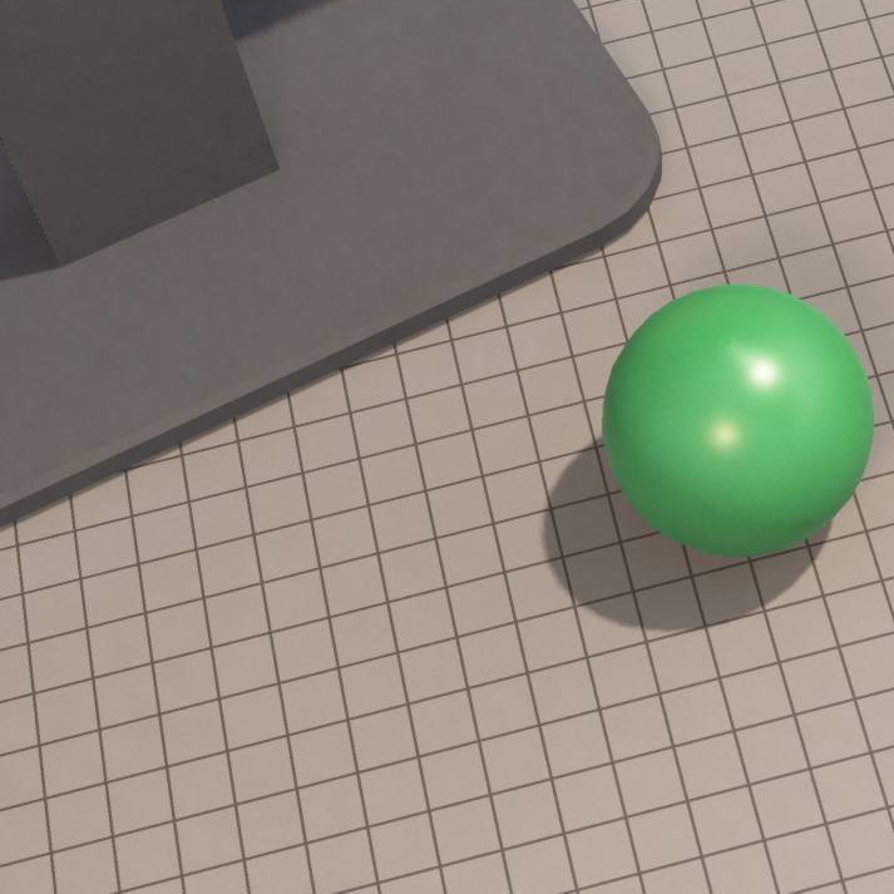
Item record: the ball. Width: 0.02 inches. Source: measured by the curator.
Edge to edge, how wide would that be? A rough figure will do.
It looks closer to 2 inches, so I'd double-check that 0.02 inches.

